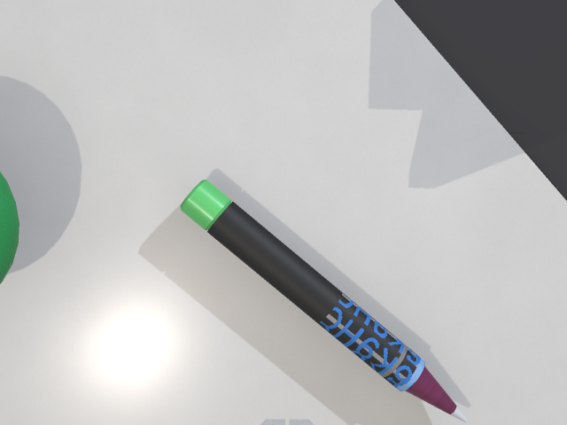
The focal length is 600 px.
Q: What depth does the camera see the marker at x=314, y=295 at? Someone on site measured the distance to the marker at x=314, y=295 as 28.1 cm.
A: 28.1 cm
